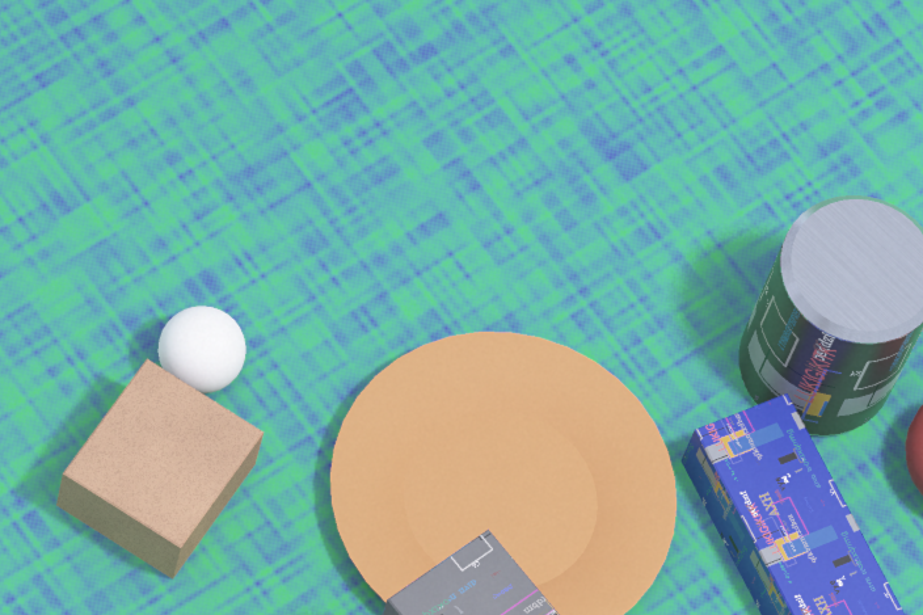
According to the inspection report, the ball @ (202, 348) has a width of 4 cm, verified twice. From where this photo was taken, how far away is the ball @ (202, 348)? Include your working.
Physical size = 4.0 cm (from the question)
Endpoints: (166, 323), (240, 369)
Apparent size = sqrt((240 - 166)^2 + (369 - 323)^2) = 87 px
Focal length: about 5790 px
Depth = focal length * physical size / apparent size = 5790 * 4.0 / 87 = 266.2 cm
